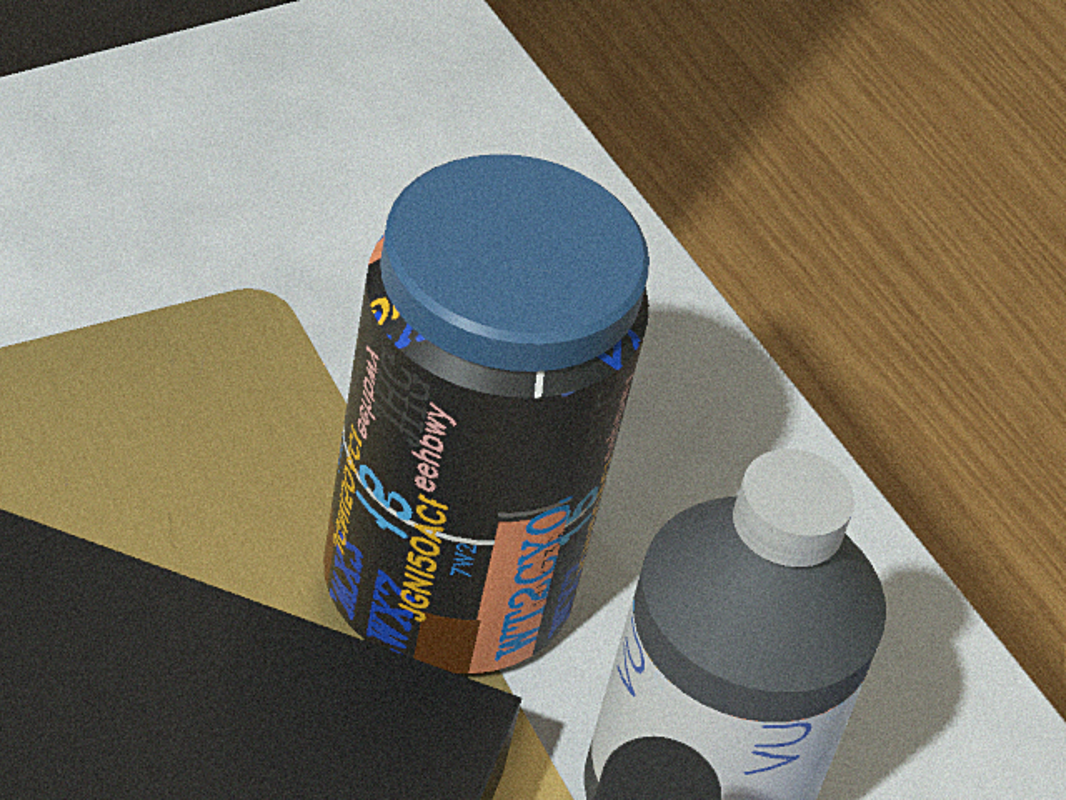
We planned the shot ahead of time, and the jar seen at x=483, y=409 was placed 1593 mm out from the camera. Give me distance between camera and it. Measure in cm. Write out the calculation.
Depth: about 159.3 cm (as stated)
There's nothing to calculate: the depth is 159.3 cm.
